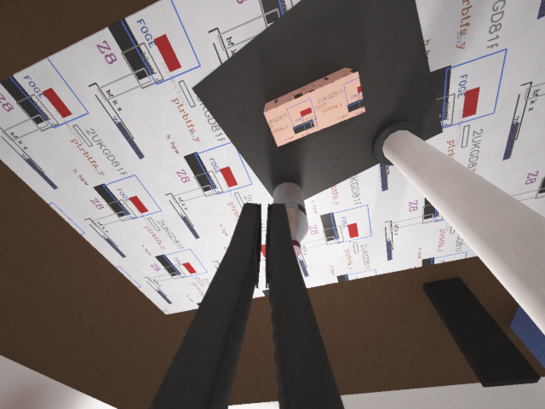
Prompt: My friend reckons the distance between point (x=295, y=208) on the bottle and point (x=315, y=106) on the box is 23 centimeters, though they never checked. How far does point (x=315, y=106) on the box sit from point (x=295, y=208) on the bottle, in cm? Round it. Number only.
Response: 18

